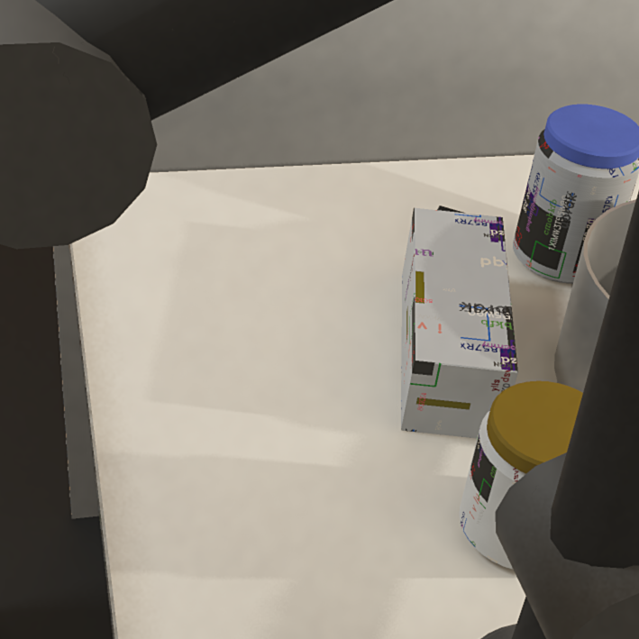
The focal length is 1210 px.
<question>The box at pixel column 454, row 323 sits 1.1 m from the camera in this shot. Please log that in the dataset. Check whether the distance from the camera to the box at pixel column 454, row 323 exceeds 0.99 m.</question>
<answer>yes</answer>
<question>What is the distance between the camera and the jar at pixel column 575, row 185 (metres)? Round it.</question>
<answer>Depth: 1.22 m.</answer>
